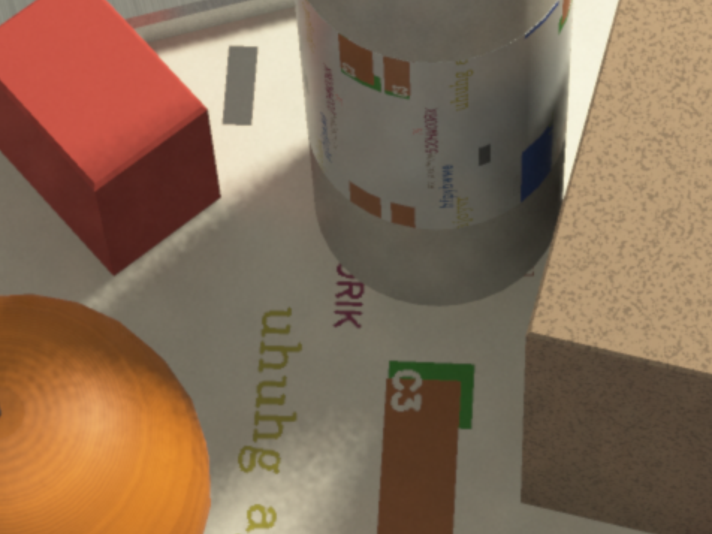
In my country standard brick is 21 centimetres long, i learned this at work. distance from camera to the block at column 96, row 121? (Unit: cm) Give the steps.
Actual size ≈ 6.5 cm
Endpoints: (6, 21), (187, 222)
Apparent size = √((187 - 6)² + (222 - 21)²) = 270 px
Focal length ≈ 3350 px
Depth = focal length × actual size / apparent size = 3350 × 6.5 / 270 = 80.6 cm
